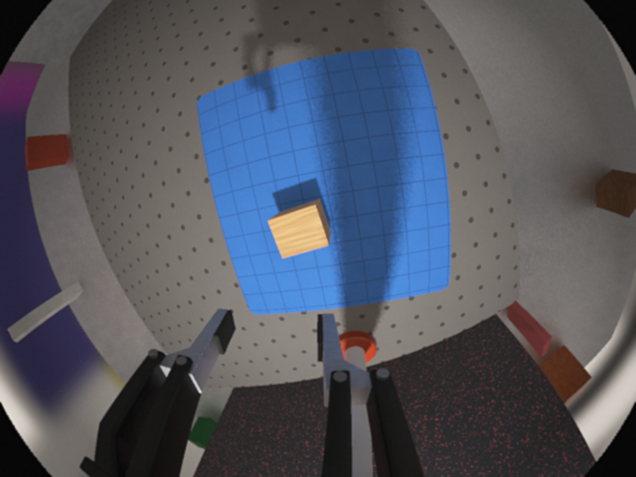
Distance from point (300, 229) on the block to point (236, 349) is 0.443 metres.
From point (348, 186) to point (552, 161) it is 1.899 metres.
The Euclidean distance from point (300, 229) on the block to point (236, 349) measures 0.443 metres.
